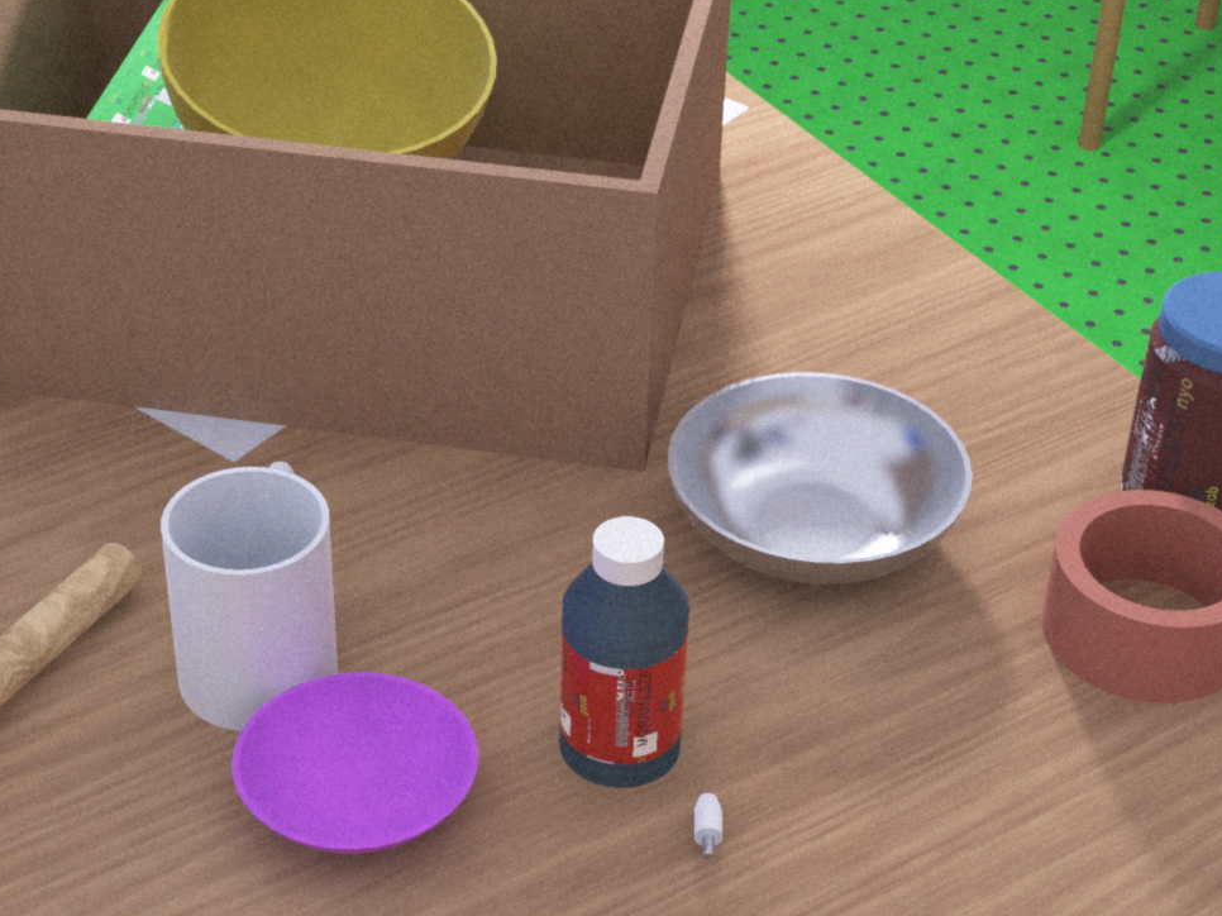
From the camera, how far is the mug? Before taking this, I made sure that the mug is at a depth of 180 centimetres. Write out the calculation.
Depth = 180.0 cm, as given
There's nothing to calculate: the depth is 180.0 cm.
